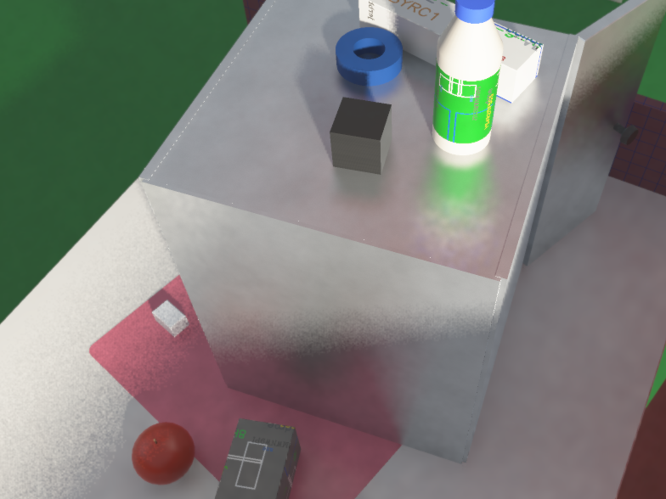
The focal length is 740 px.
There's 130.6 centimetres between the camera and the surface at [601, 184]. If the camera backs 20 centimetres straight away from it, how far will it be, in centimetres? 150.6 centimetres
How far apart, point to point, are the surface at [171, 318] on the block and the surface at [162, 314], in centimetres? 1.8 centimetres
